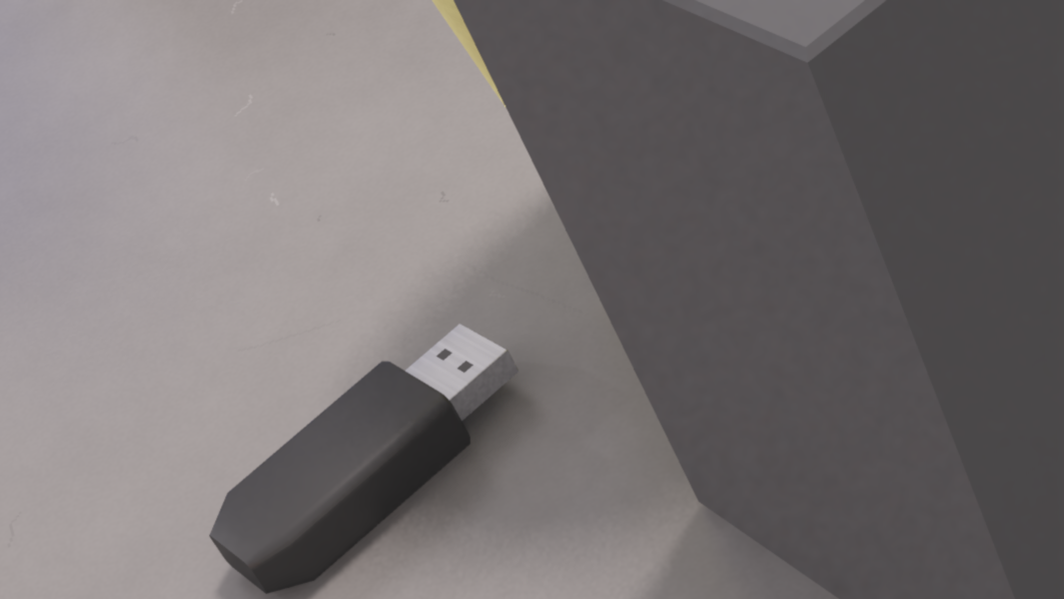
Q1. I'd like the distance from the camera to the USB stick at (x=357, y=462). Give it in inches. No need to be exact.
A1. I'd say 13 inches.

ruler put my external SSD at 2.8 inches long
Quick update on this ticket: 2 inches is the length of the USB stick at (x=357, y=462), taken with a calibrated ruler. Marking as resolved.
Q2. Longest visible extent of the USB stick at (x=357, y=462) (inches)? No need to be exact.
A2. It's 2 inches long.

